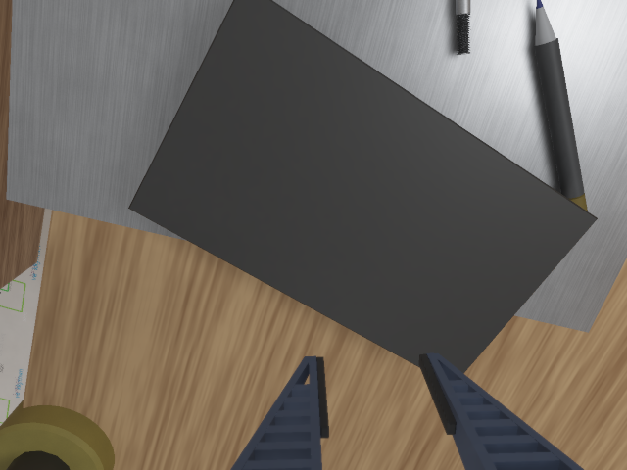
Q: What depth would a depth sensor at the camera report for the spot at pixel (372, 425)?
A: About 36.1cm
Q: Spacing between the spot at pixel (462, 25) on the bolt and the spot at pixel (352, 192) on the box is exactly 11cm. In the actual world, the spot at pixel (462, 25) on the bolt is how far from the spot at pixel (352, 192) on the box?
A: 11cm
